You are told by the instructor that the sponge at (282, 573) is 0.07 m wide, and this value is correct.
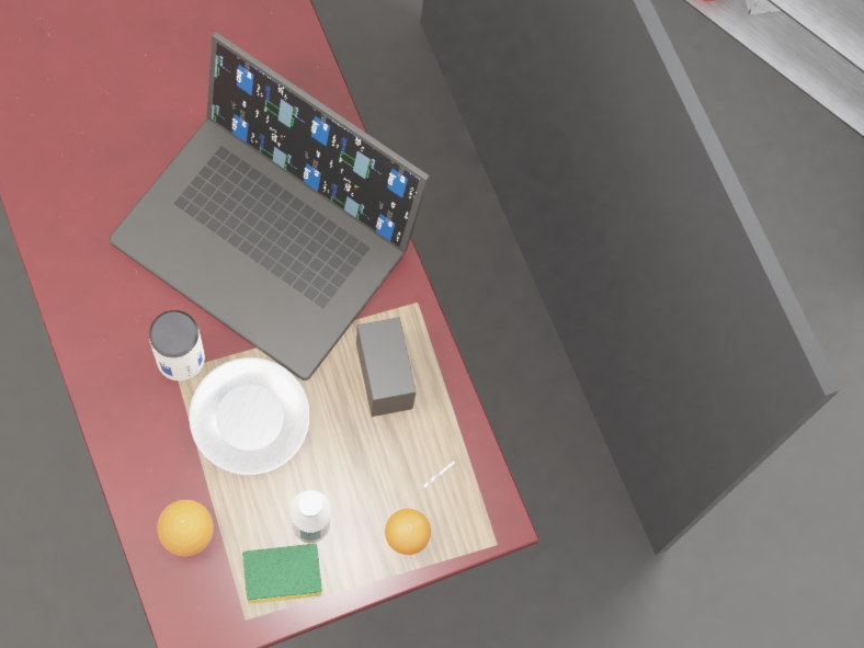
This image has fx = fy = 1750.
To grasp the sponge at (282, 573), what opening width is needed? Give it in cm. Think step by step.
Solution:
Real size = 7.0 cm (given)
So the width is 7.0 cm.
